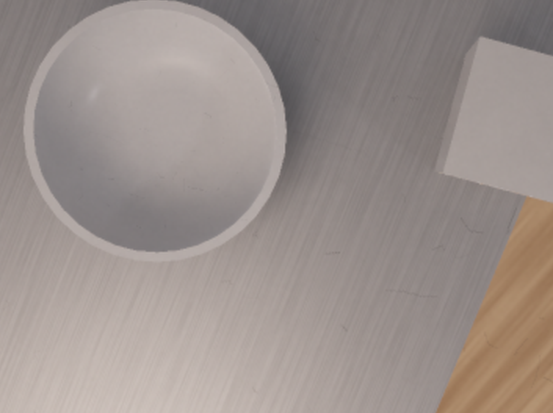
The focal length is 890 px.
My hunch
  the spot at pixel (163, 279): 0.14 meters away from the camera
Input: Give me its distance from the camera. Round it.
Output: Around 0.31 meters
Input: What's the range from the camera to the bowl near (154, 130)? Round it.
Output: Around 0.3 meters
